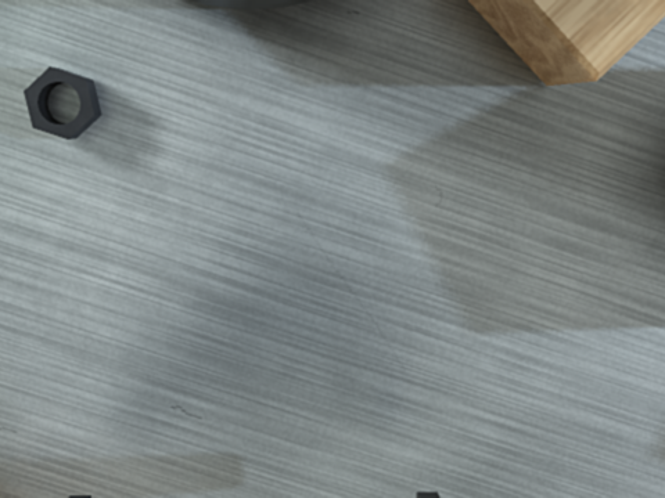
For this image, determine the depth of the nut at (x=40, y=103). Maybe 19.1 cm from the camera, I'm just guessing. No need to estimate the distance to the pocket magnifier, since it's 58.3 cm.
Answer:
I'd say 16.4 cm.
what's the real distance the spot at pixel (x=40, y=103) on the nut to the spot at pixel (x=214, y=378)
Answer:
6.9 cm
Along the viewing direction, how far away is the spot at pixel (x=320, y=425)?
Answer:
Depth: 18.3 cm.
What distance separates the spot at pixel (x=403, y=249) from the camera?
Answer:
The spot at pixel (x=403, y=249) sits about 17.7 cm away.
